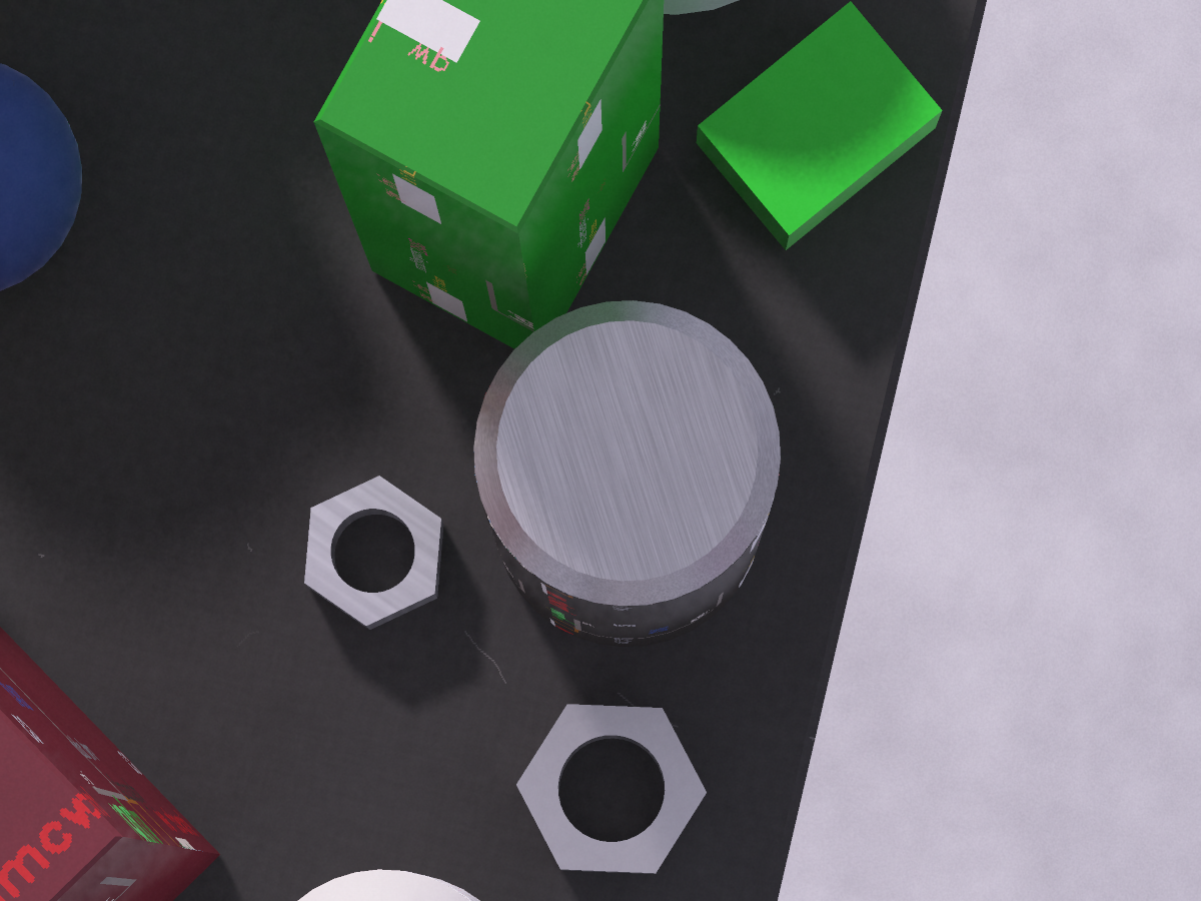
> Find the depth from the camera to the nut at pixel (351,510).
98.4 cm
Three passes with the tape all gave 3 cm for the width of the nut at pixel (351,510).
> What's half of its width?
1.5 cm
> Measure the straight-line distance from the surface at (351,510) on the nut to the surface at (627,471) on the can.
13.3 cm
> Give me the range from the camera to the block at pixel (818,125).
98.7 cm
